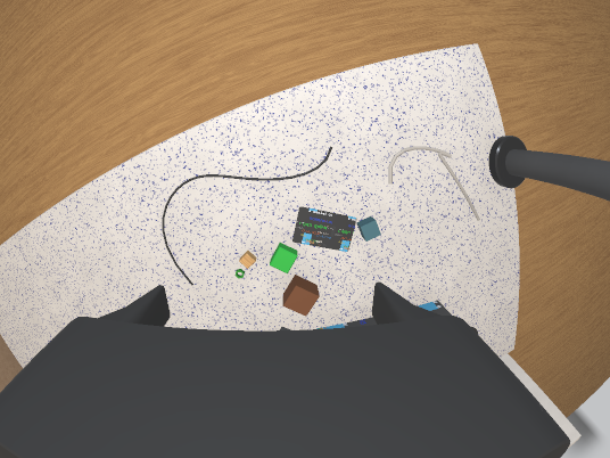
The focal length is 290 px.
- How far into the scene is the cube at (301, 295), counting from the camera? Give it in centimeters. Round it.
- The camera is 40 cm from the cube at (301, 295).
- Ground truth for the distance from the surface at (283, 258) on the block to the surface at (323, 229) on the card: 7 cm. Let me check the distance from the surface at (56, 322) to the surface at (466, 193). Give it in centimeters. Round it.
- 84 cm
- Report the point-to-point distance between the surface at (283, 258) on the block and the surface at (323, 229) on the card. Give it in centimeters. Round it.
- It comes to 7 cm.
